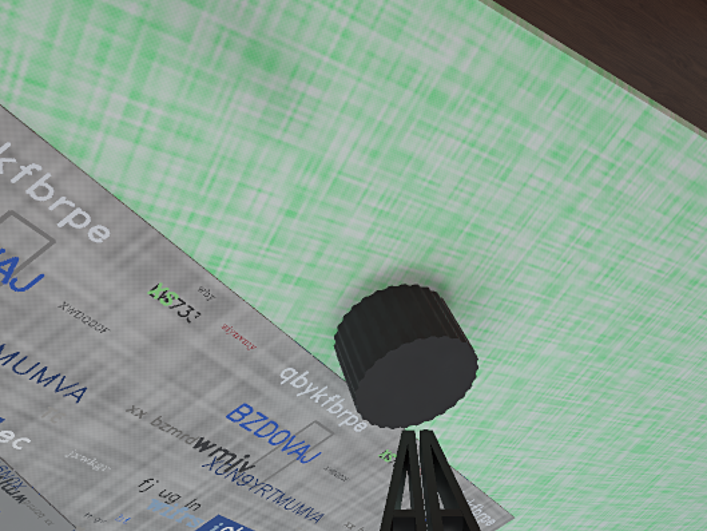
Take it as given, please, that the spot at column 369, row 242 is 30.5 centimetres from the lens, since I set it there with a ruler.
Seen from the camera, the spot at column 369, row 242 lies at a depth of 30.5 centimetres.
